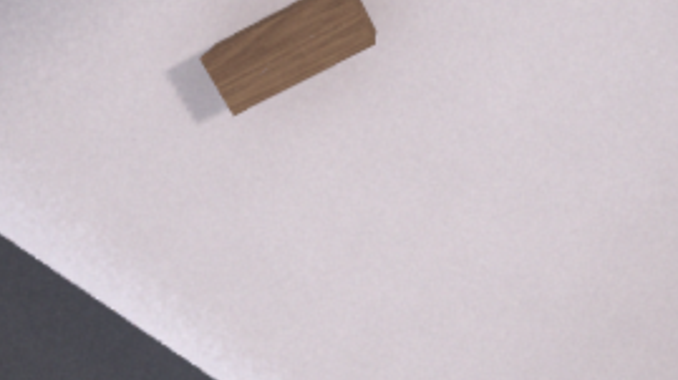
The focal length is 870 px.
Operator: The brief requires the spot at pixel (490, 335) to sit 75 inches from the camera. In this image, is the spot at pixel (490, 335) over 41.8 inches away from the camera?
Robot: No
